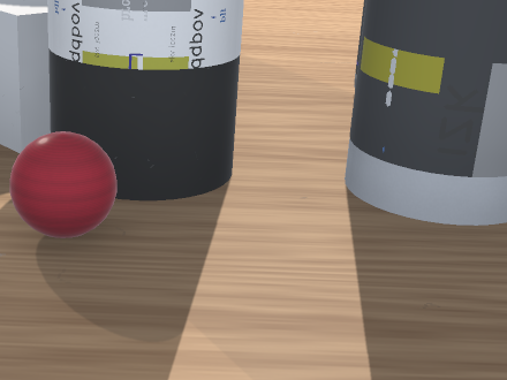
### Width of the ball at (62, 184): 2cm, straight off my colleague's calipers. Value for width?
2cm.

